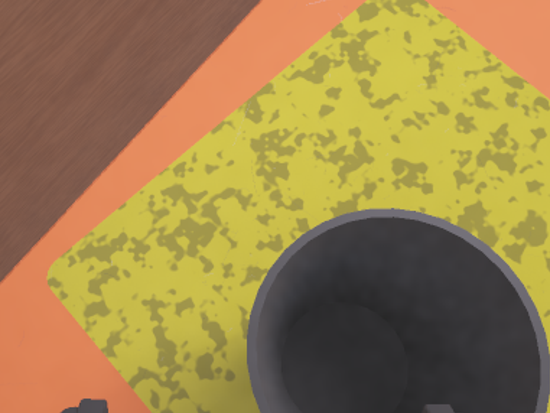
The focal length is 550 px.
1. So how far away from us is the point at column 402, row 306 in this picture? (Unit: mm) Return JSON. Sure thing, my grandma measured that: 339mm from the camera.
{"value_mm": 339}
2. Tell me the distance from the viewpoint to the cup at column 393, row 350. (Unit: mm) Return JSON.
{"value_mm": 361}
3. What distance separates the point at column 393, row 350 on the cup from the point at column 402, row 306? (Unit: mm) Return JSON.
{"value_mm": 39}
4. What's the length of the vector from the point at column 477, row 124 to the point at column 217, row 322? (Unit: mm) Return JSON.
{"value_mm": 238}
